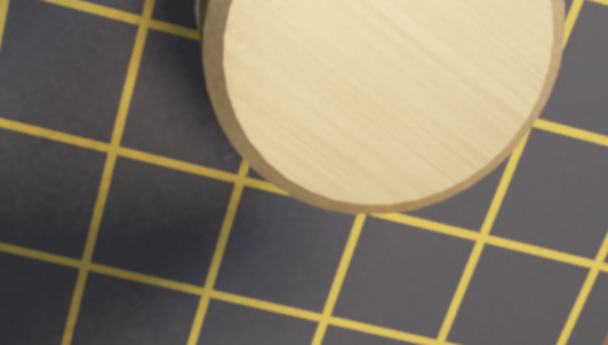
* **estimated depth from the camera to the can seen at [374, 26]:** 7 in.
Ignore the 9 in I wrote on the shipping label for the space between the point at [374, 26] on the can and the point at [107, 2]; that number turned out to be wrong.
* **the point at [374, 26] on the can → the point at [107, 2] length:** 5 in.
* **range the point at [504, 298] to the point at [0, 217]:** 7 in.
